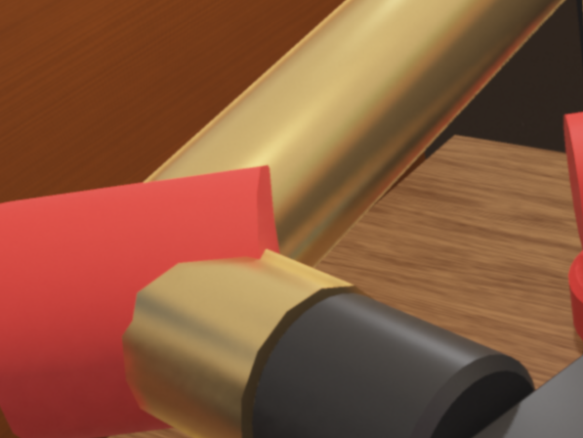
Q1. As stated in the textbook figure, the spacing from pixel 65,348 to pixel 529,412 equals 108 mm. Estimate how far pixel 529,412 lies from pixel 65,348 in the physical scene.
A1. I get 108 mm.

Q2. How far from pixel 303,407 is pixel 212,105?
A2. 449 mm

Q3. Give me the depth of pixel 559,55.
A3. The depth is 2476 mm.

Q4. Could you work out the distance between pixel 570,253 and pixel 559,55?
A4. Straight line: 1802 mm.

